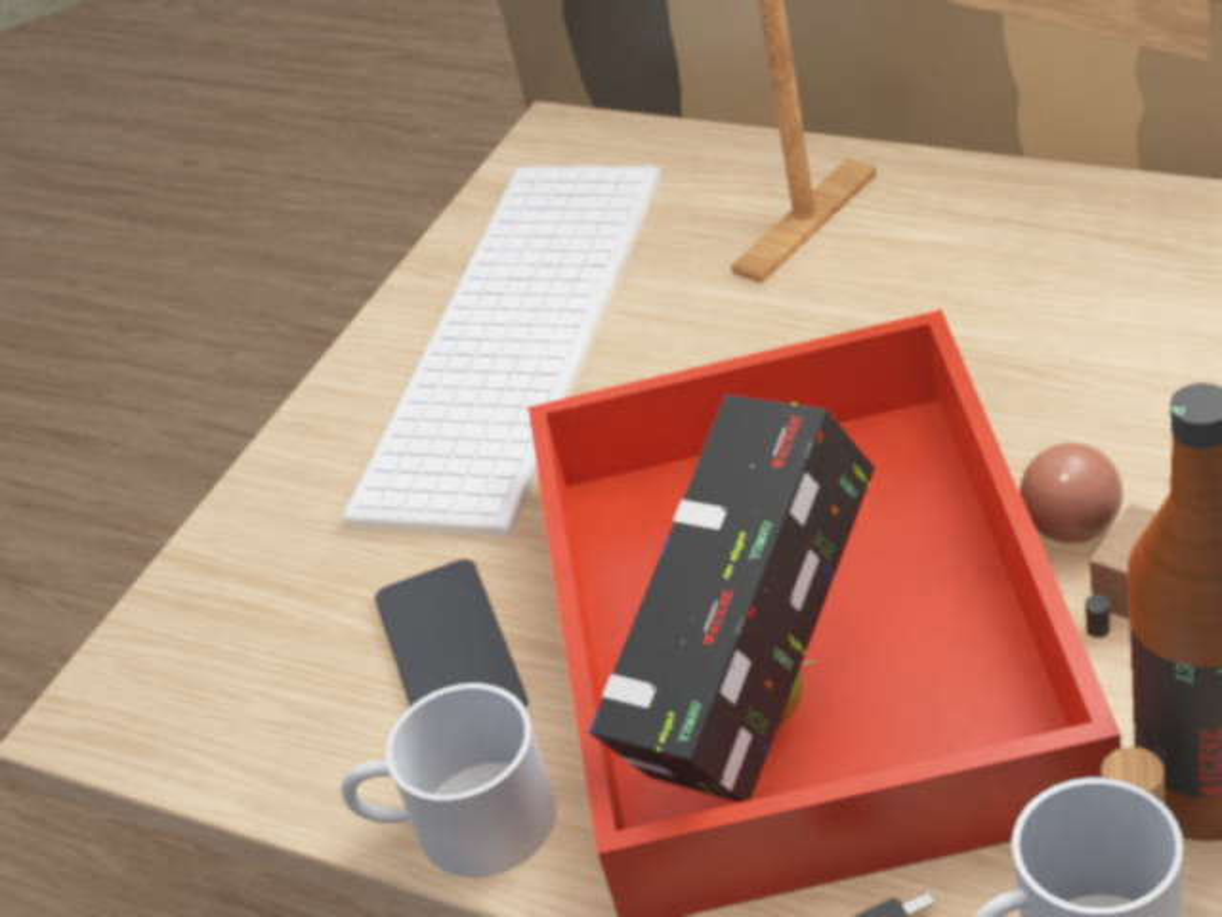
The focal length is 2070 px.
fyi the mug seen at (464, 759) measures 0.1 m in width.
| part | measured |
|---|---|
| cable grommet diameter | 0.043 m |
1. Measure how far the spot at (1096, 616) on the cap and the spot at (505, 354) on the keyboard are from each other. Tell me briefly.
It comes to 0.46 m.
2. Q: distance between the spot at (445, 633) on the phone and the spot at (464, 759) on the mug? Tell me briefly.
I get 0.1 m.
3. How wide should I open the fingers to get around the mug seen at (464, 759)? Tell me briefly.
0.1 m wide.
